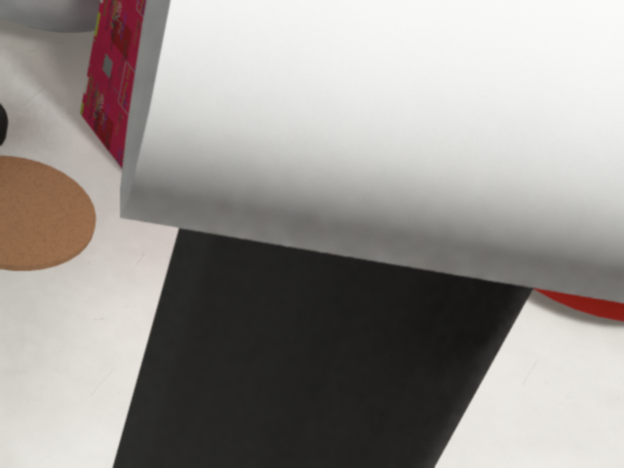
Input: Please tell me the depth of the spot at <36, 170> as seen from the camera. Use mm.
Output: Roughly 1138 millimetres
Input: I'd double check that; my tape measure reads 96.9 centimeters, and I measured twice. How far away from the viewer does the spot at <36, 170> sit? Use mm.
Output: 969 millimetres
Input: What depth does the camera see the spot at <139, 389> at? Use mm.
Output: Roughly 444 millimetres
